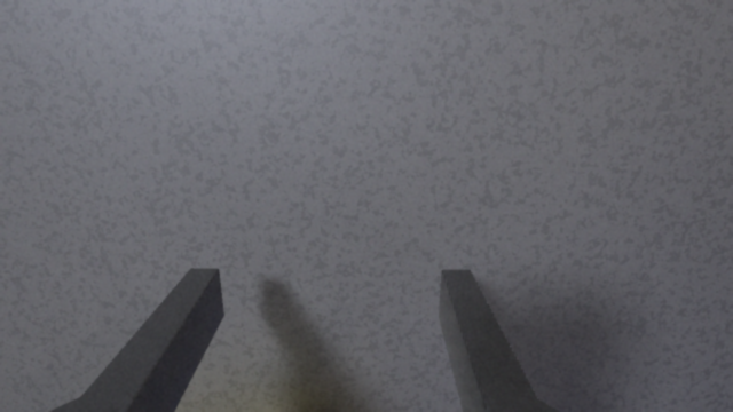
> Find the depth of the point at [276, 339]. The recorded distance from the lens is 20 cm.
20 cm
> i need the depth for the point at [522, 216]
about 18.5 cm
